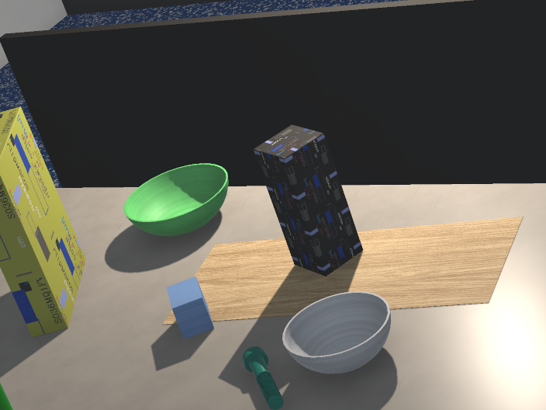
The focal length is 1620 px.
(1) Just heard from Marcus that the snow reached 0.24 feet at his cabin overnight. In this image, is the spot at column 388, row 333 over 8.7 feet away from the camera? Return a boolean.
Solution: False
